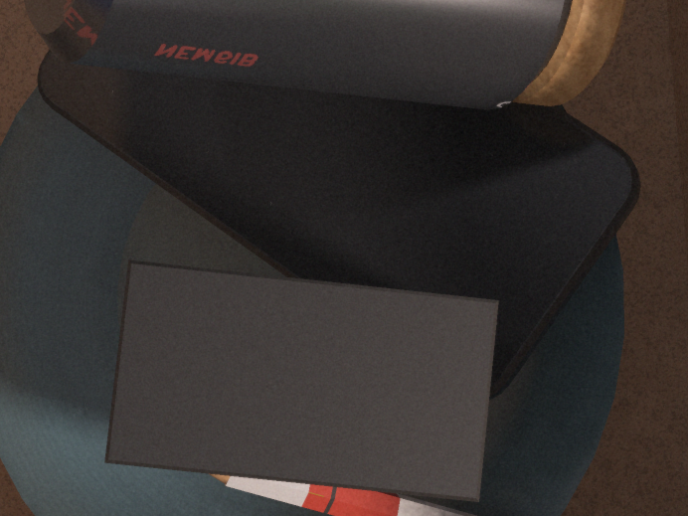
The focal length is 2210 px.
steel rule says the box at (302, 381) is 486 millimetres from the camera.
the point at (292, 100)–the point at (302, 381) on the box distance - 128 millimetres
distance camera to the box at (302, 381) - 486 millimetres
